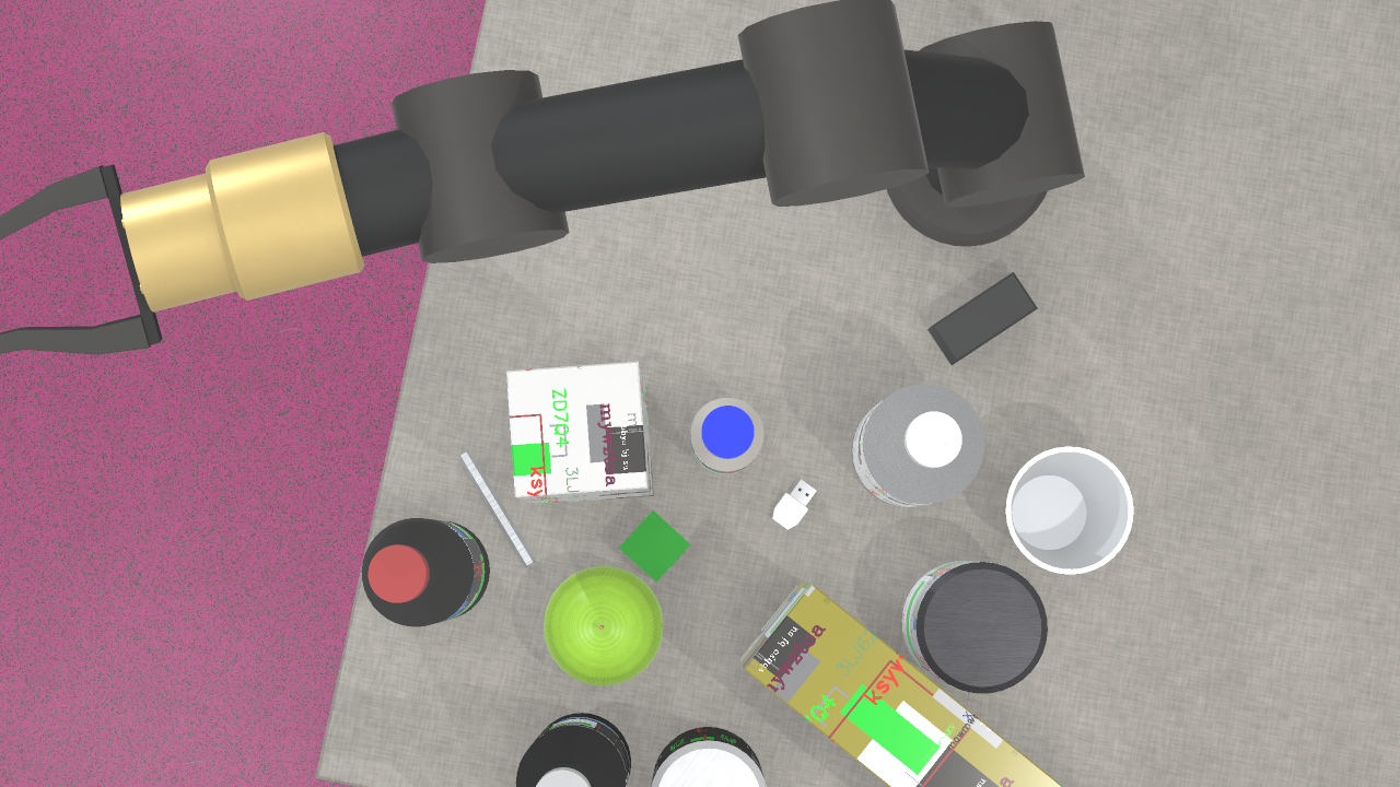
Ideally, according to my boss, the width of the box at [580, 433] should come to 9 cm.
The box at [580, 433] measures 7 cm across.
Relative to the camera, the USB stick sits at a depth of 159 cm.
